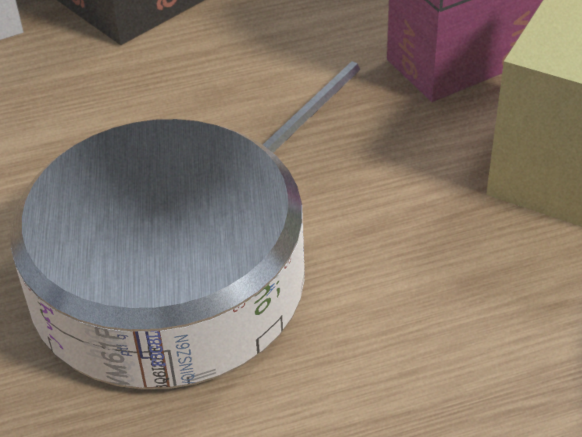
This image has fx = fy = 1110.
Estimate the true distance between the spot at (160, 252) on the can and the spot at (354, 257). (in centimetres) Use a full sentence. A string stretched from the spot at (160, 252) on the can to the spot at (354, 257) would measure 7.1 cm.
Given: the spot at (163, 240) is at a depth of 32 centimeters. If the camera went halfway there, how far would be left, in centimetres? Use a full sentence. Going by the figure you gave, it's 16 cm.
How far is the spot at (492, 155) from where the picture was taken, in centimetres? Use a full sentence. The spot at (492, 155) sits 36.7 cm from the camera.
